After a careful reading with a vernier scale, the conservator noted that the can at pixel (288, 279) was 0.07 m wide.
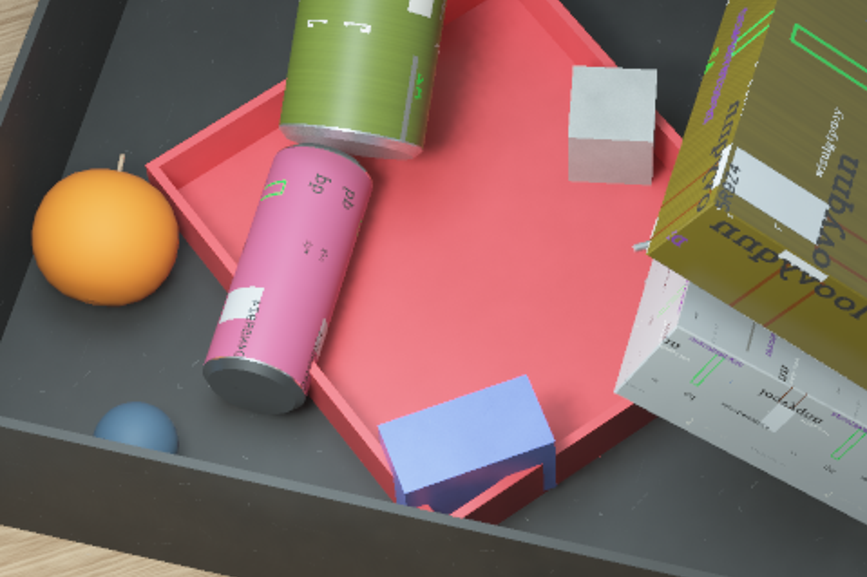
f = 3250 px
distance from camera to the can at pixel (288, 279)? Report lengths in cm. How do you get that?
Real size ≈ 7.0 cm (as stated)
Edges: (240, 262), (338, 294)
Size in the image = √((338 − 240)² + (294 − 262)²) = 103 px
Depth = focal length × real size / size in the image = 3250 × 7.0 / 103 = 220.9 cm
